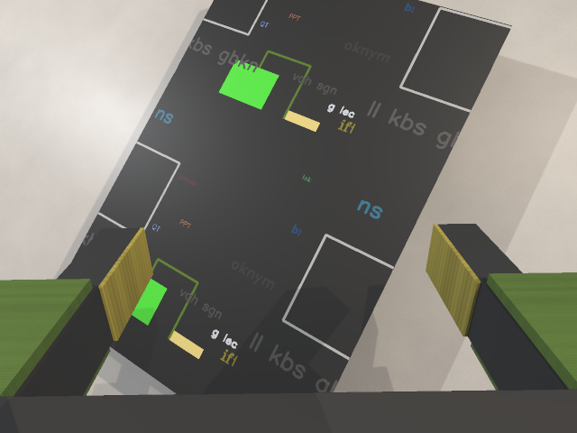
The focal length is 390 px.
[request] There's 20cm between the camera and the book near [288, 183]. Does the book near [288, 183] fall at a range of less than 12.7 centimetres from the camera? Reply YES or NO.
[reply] NO
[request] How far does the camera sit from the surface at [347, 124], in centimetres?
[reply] 19.8
